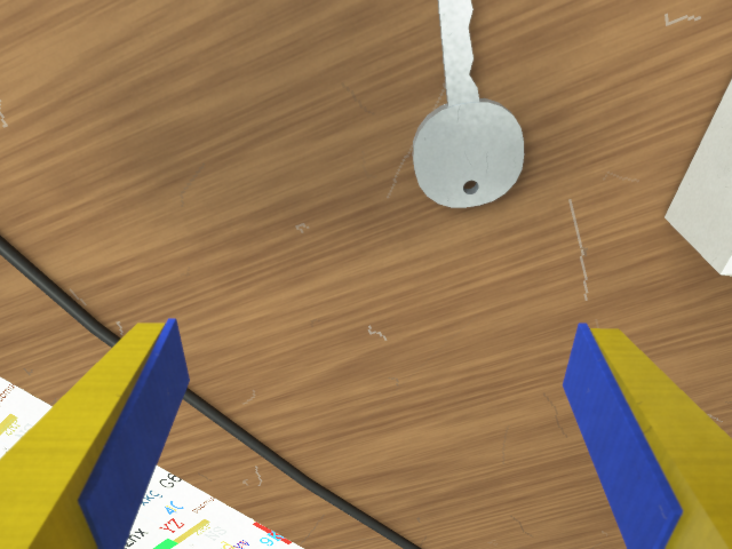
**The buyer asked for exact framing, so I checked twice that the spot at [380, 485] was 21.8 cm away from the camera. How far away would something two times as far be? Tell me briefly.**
Going by the figure you gave, it's 43.6 cm.

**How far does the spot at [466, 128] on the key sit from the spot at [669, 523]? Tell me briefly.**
I get 10 cm.

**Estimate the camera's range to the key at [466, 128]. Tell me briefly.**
13.9 cm from the camera.

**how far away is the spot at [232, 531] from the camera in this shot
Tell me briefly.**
It's 23.3 cm away.

